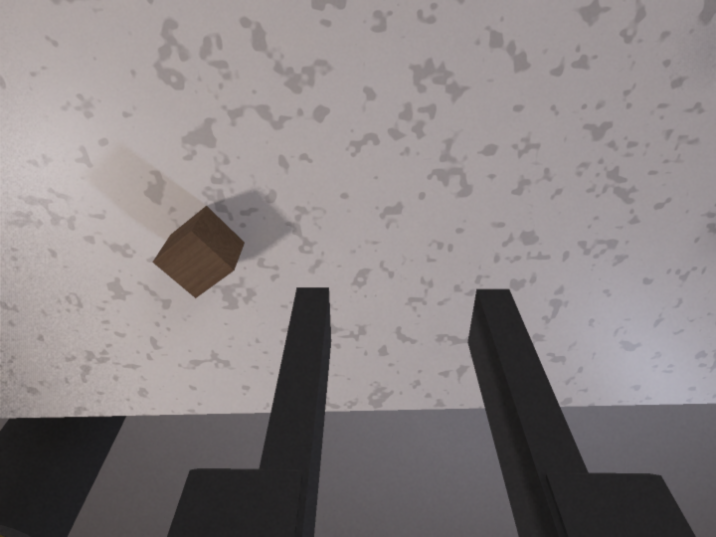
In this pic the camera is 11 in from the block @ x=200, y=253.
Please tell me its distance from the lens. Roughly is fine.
11 in

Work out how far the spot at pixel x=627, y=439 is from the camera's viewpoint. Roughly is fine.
approximately 90 in

